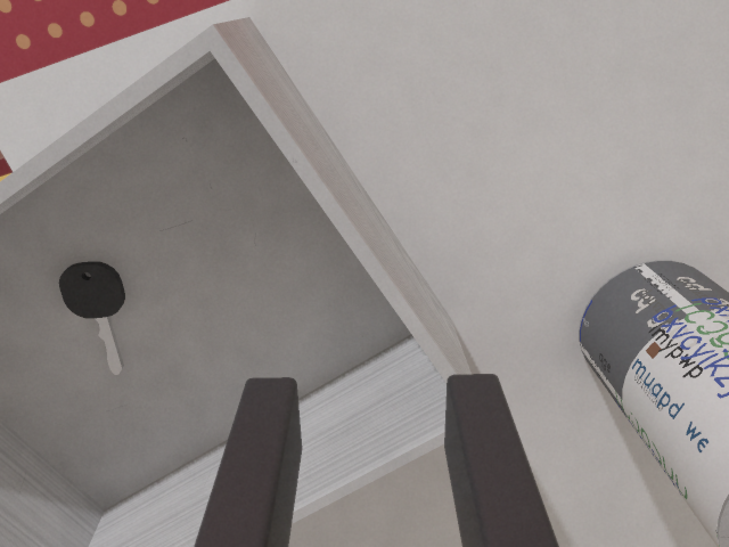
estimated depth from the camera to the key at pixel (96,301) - 10.3 inches
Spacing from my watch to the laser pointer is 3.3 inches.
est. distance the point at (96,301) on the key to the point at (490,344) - 7.2 inches
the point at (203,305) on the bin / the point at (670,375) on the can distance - 7.6 inches
